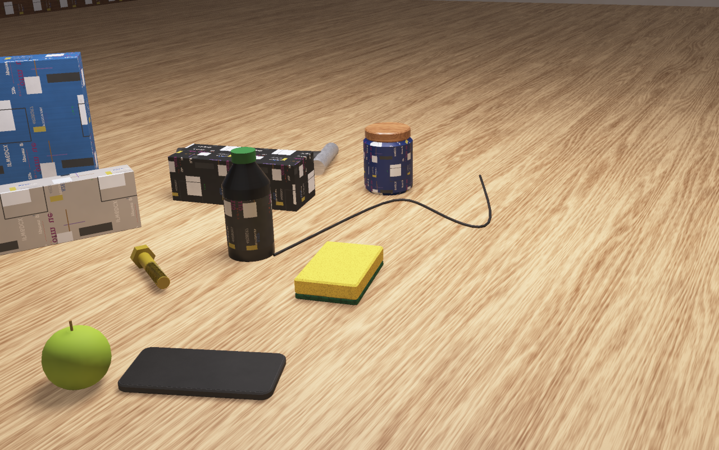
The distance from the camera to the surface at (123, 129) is 161.9 cm.
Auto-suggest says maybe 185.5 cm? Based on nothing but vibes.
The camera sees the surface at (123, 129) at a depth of 161.9 cm.
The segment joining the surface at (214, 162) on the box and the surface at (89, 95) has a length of 98 cm.
